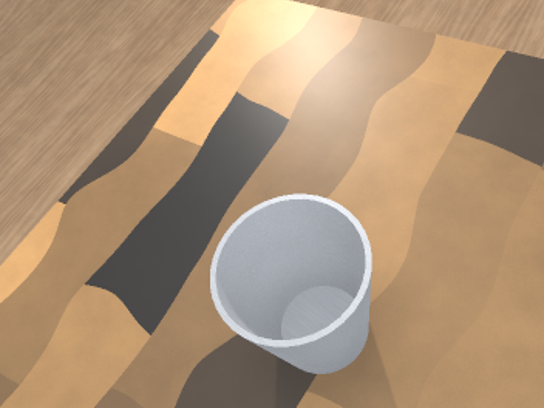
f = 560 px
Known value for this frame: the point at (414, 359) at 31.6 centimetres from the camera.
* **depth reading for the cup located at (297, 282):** 34.3 centimetres
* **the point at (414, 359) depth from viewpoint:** 31.6 centimetres
